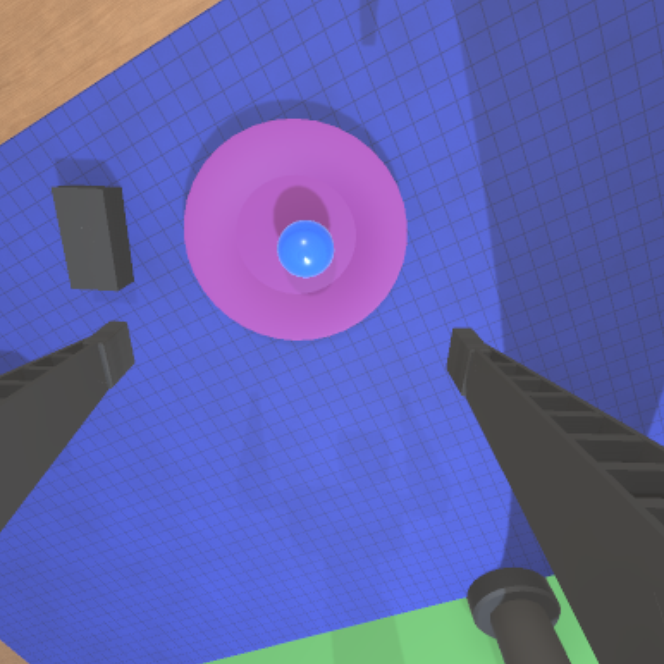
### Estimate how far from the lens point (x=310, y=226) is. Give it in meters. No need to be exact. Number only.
0.22

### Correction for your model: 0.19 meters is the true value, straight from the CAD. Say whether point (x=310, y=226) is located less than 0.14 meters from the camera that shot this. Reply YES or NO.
NO

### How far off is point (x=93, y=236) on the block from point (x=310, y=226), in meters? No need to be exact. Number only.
0.14

